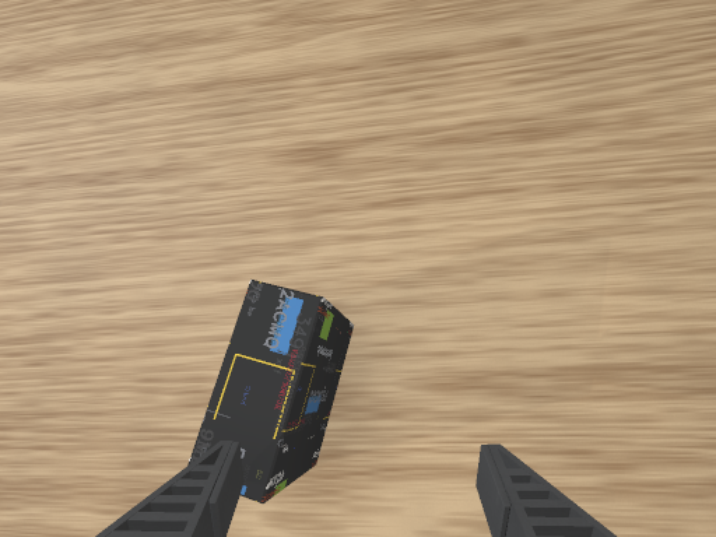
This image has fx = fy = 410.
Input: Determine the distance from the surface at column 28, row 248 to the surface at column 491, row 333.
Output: 280 mm
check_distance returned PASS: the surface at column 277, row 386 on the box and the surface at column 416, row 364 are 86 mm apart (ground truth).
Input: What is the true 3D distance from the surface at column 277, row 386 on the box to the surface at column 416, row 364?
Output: 86 mm
